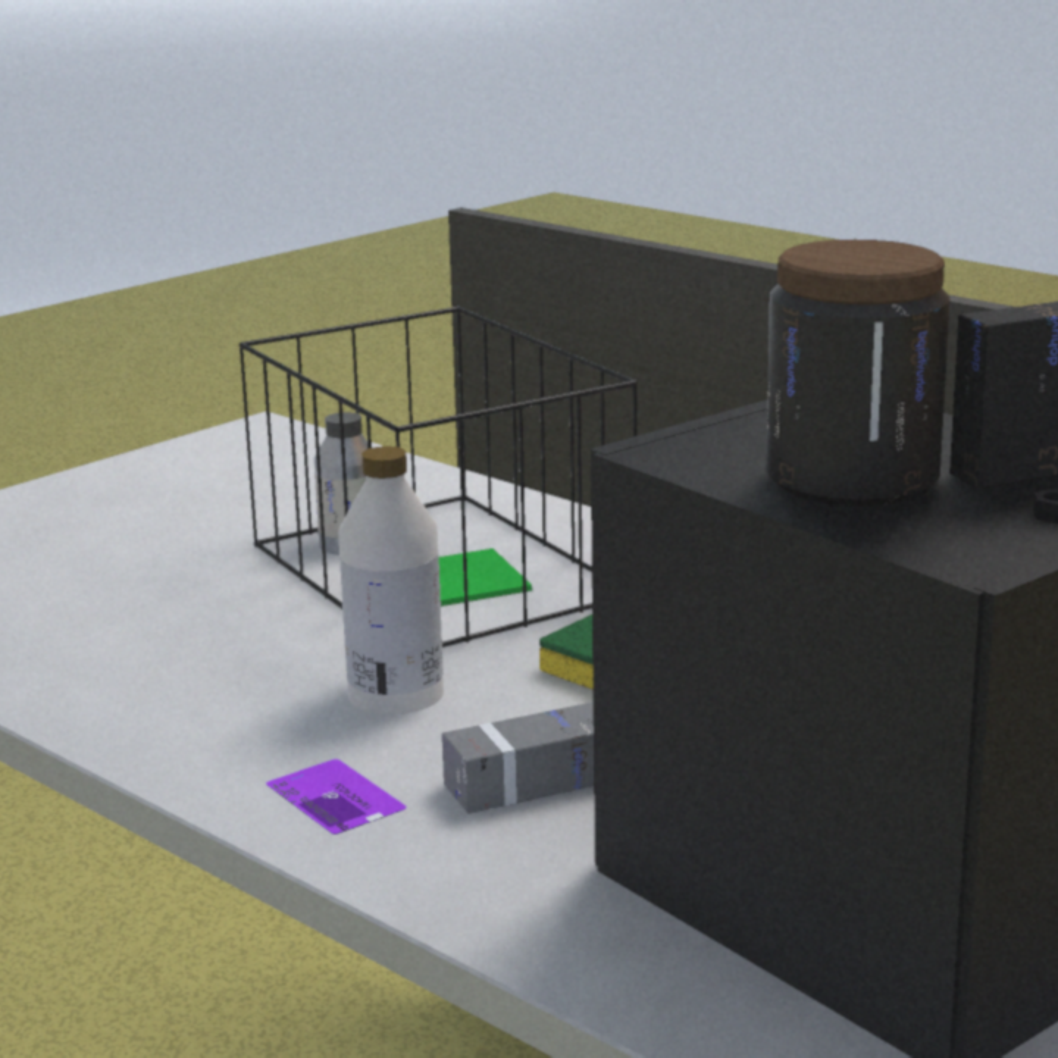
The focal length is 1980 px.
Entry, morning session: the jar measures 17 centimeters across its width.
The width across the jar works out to 17 centimeters.
